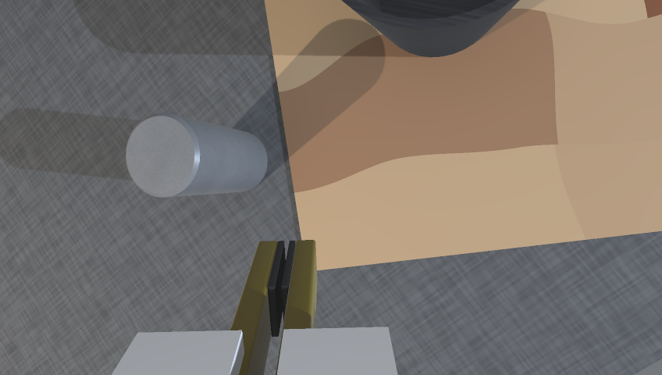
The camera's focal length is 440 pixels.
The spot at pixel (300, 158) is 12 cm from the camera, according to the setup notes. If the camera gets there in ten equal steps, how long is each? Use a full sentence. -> Going by the figure you gave, it's 1.2 cm.
